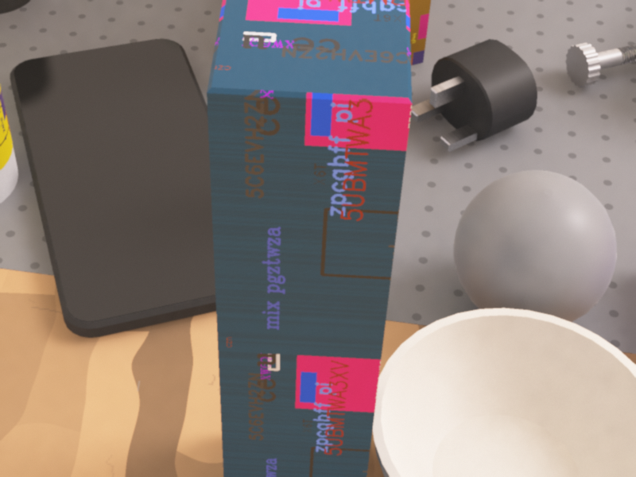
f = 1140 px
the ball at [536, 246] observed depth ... 14.8 inches
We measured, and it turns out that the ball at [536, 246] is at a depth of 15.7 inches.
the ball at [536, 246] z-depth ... 15.7 inches
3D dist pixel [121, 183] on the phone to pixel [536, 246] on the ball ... 7.1 inches
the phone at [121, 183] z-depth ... 18.8 inches
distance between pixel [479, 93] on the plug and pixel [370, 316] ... 9.4 inches
